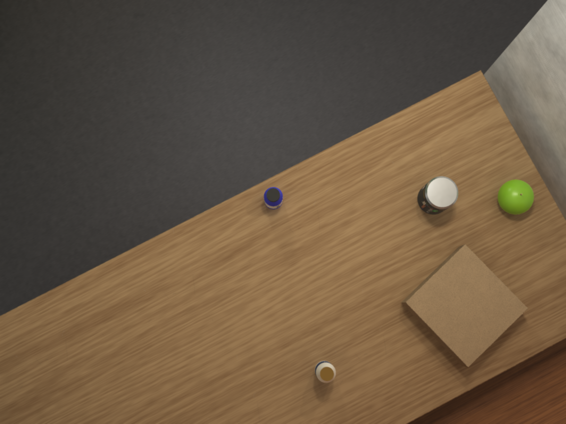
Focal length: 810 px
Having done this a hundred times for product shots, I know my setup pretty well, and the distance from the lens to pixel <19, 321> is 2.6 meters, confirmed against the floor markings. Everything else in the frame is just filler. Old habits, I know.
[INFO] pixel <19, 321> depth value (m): 2.6
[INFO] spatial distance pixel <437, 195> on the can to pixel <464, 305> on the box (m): 0.35
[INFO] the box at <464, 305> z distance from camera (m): 2.52
